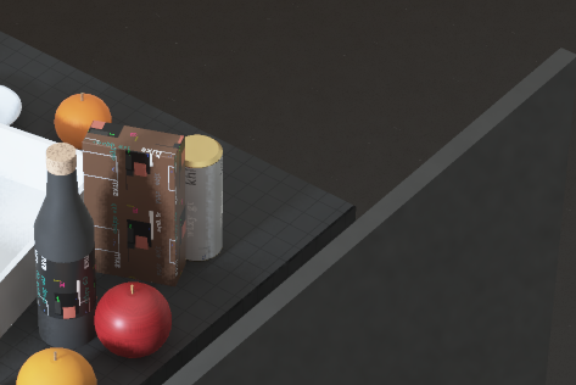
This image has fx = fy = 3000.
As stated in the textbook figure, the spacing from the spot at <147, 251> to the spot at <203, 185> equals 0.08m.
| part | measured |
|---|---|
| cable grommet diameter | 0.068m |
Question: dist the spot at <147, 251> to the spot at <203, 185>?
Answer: It comes to 0.08m.

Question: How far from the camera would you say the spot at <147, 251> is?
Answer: That's 2.73m.

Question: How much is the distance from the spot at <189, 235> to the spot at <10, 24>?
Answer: I get 1.77m.

